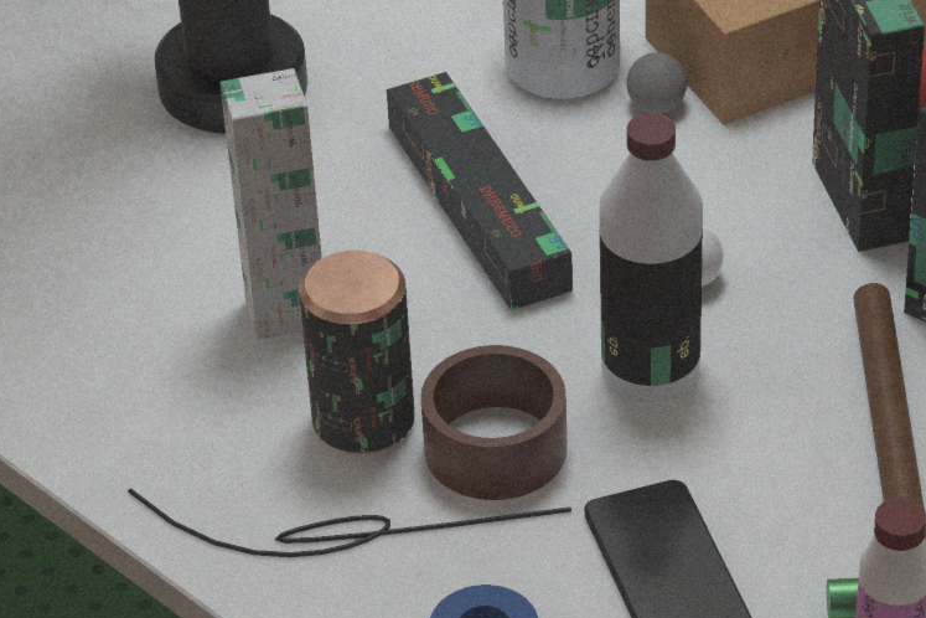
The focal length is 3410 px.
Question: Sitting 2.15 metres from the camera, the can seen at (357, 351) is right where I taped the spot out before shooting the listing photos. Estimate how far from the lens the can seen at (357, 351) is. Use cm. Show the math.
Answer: Depth ≈ 215.0 cm (from the question)
No estimate is needed, so the answer is 215.0 cm.
